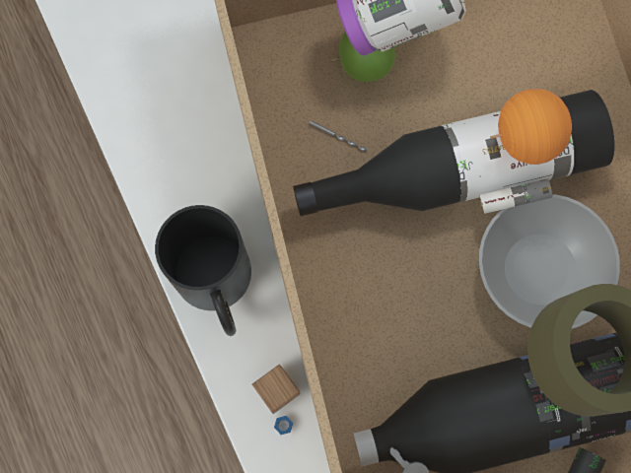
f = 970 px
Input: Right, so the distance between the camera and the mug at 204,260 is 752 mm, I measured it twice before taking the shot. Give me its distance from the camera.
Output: 752 mm
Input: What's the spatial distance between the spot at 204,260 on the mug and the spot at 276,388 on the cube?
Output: 118 mm
